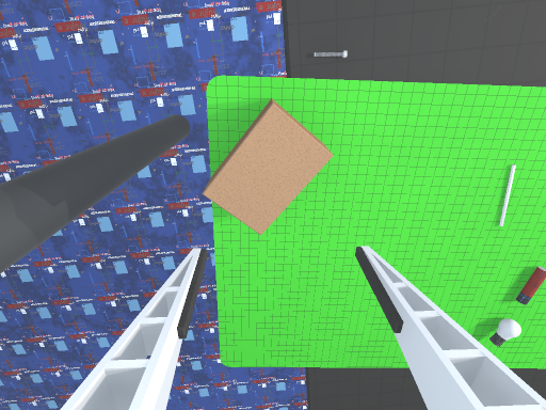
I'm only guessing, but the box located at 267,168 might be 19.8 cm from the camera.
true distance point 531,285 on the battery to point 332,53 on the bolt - 31.6 cm
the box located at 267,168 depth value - 21.3 cm
